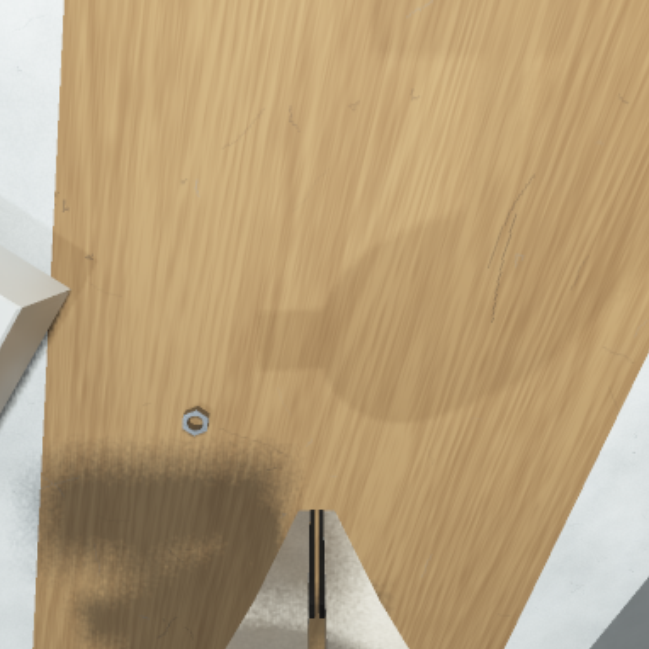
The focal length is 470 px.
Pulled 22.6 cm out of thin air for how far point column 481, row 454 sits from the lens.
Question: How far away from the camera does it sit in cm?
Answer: 20.1

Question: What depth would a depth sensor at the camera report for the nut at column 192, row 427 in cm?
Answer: 18.2

